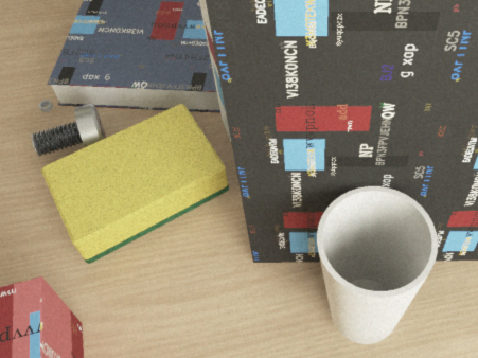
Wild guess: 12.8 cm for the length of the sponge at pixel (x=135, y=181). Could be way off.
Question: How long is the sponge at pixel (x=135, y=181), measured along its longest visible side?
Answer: 11.3 cm

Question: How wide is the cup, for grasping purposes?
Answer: 6.2 cm

